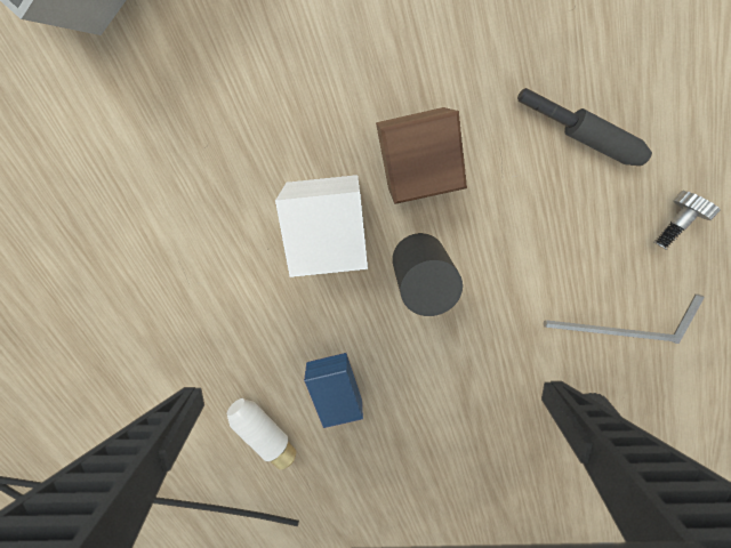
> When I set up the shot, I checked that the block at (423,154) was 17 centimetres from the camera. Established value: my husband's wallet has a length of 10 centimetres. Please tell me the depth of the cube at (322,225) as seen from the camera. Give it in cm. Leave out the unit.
17.7
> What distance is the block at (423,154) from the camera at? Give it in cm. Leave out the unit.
17
